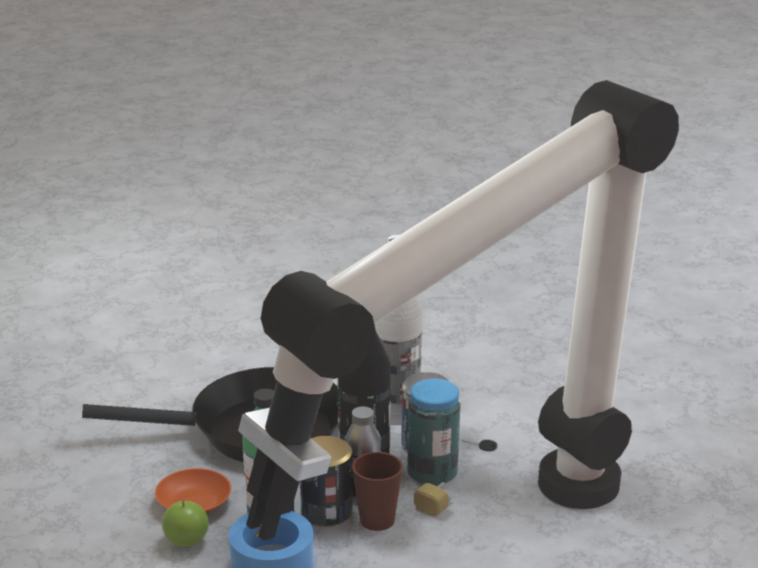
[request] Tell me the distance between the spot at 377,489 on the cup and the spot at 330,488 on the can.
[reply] Somewhere around 0.07 meters.
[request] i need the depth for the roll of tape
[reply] The camera is 1.76 meters from the roll of tape.
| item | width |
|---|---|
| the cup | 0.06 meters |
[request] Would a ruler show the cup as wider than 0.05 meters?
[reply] Yep.
